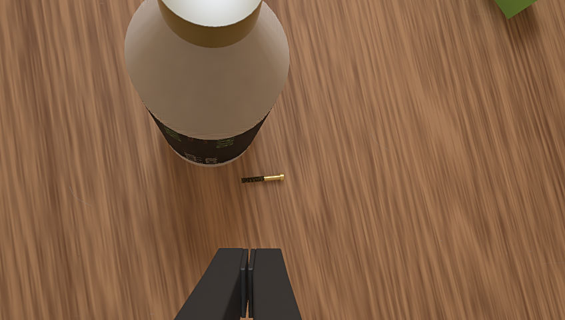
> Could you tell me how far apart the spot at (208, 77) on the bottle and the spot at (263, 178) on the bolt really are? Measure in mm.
140
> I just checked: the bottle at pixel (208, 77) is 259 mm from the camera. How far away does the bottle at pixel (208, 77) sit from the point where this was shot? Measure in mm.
259
